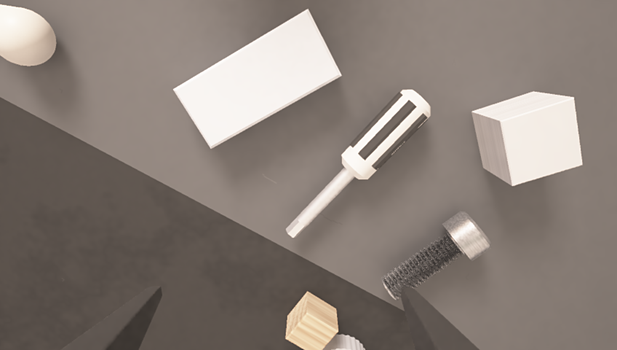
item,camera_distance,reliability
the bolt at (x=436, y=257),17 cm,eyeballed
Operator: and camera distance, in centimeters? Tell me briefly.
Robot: The depth of the bolt at (x=436, y=257) is 21 cm.
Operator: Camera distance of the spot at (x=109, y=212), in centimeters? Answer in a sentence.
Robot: The camera is separated from the spot at (x=109, y=212) by 22 cm.
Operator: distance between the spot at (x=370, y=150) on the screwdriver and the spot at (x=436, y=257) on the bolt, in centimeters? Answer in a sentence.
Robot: A straight line from the spot at (x=370, y=150) on the screwdriver to the spot at (x=436, y=257) on the bolt would be 7 cm long.
